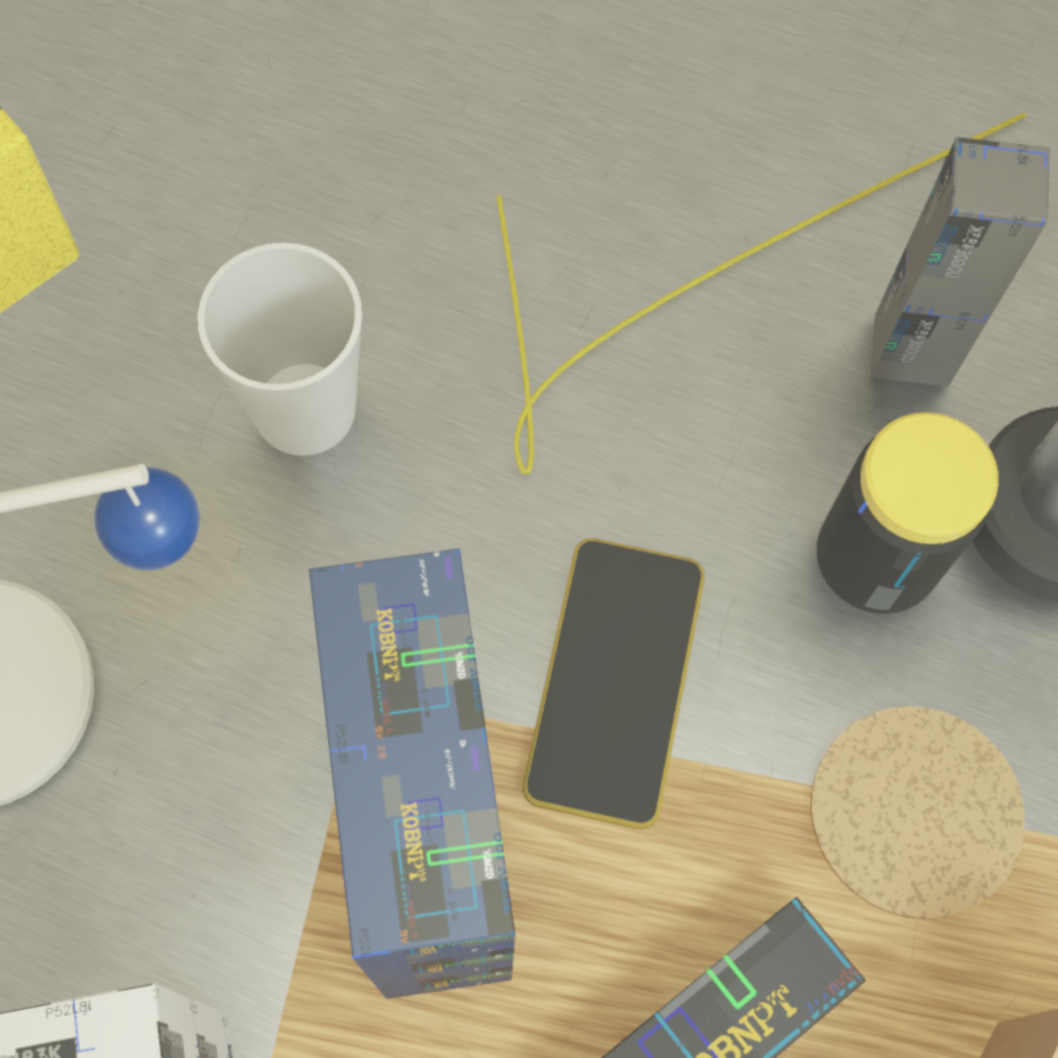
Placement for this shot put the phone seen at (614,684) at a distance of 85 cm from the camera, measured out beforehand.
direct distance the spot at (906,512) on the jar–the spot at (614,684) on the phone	17.5 cm
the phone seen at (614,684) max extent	14.1 cm
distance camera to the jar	76.3 cm
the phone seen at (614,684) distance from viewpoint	85 cm
